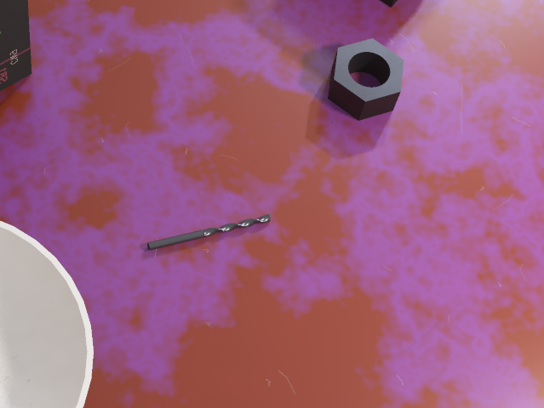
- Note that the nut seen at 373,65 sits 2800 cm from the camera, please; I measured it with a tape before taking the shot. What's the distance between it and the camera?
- I think there's been a mix-up: it looks like 73.3 cm, not 2800 cm.
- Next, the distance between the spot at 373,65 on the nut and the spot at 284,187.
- Approx. 9.5 cm.
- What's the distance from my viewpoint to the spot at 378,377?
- Approx. 65 cm.
